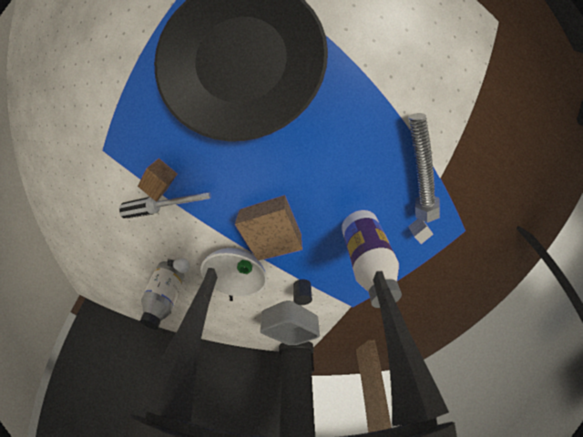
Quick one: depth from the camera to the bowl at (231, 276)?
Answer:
31.9 centimeters
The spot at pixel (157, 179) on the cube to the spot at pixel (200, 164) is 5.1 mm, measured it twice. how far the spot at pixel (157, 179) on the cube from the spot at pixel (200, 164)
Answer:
About 5.1 centimeters, going by the photo. Is 5.1 mm a typo?
